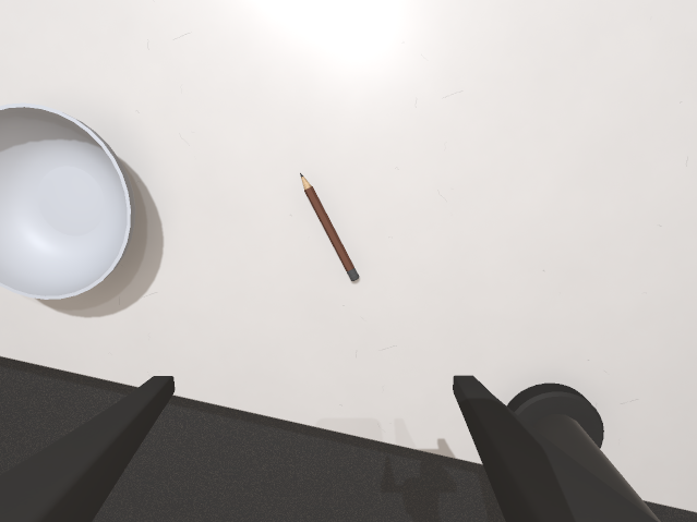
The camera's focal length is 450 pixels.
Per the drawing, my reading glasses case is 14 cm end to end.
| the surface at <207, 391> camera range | 44.6 cm |
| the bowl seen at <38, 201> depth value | 40.9 cm |
